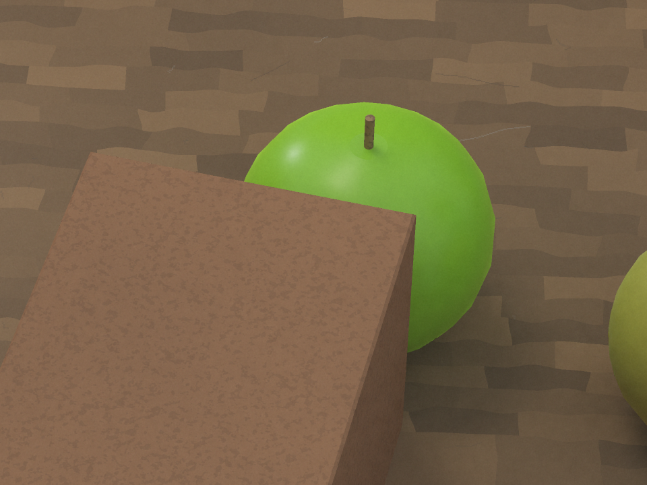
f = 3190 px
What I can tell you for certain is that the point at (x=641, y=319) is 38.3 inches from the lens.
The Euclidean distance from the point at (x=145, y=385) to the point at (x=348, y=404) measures 2.2 inches.
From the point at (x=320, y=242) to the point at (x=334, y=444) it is 3 inches.
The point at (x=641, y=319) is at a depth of 38.3 inches.
